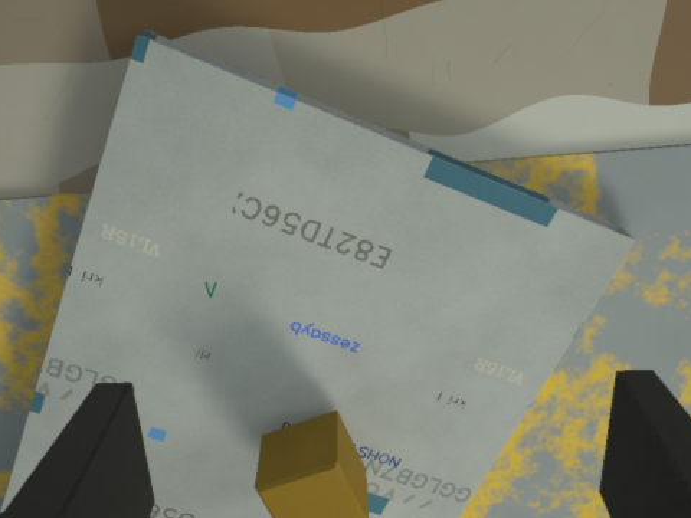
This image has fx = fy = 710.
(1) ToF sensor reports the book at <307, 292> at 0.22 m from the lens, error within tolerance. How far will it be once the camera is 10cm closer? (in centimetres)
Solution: 12
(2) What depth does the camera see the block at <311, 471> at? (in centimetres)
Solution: 21.6
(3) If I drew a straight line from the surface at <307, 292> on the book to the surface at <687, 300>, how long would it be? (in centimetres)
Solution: 12.6
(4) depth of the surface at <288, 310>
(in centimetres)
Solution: 22.3
